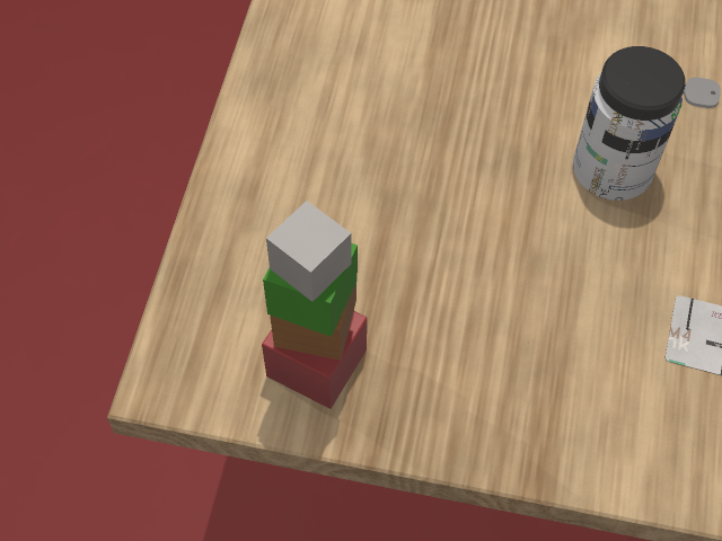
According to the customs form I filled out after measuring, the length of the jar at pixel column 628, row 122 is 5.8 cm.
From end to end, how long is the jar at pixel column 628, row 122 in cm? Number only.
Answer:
5.8
